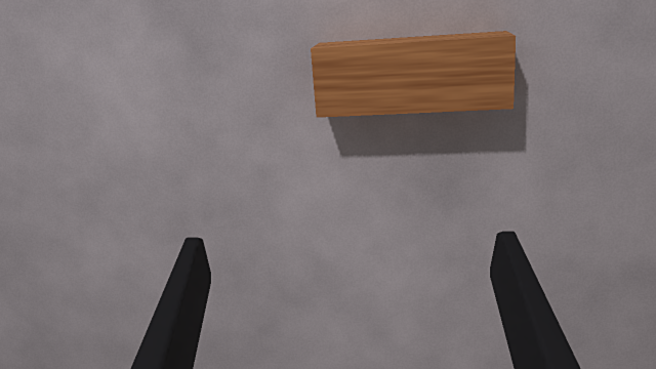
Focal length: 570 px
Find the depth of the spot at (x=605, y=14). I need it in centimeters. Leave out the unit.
23.1
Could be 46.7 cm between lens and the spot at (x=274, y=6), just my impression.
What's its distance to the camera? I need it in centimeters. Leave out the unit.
24.7
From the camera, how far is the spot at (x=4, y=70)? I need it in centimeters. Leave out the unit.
27.4
